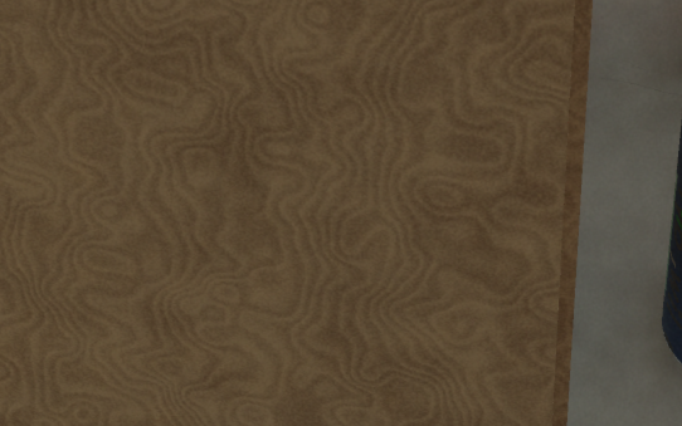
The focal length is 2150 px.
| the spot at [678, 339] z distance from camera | 0.72 m |
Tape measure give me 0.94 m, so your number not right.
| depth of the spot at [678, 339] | 0.94 m |
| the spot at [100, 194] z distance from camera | 0.6 m |
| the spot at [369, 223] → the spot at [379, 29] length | 0.07 m |
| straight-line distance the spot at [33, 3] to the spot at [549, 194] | 0.15 m |
